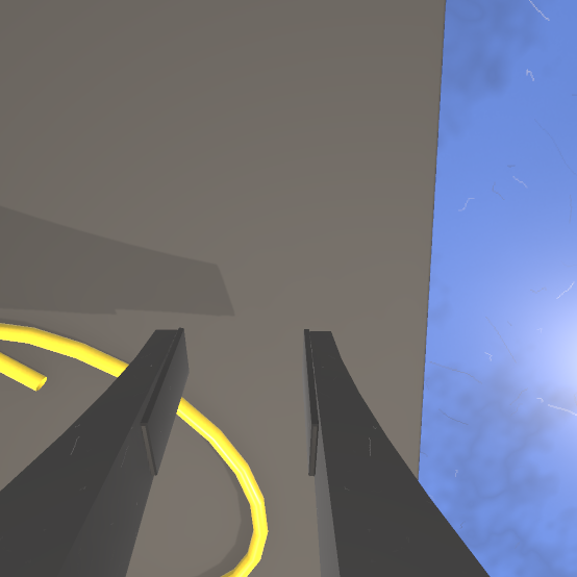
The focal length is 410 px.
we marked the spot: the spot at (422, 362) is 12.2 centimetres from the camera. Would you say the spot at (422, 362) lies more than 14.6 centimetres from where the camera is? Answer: No.
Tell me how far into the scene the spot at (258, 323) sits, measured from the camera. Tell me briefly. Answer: The camera is 11.9 centimetres from the spot at (258, 323).
